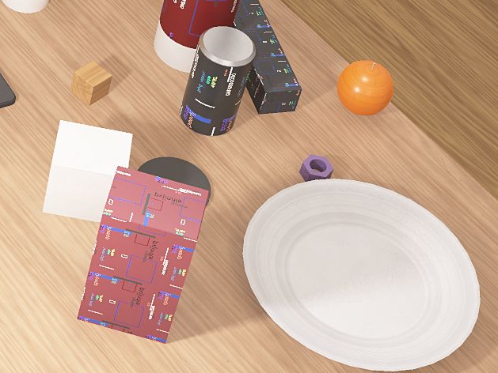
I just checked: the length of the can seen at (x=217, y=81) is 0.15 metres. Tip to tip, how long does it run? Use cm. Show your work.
Real size ≈ 15.0 cm, as given
No estimate is needed, so the answer is 15.0 cm.
